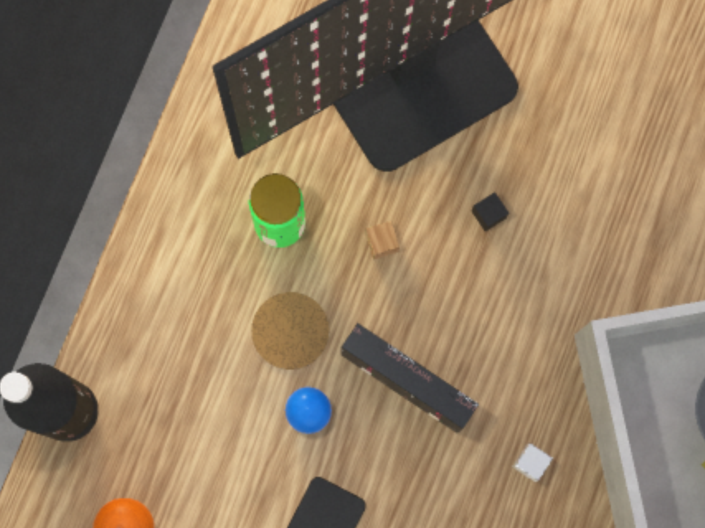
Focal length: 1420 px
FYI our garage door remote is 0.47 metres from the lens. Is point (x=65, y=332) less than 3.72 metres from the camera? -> yes
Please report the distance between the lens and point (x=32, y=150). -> roughly 2.26 metres
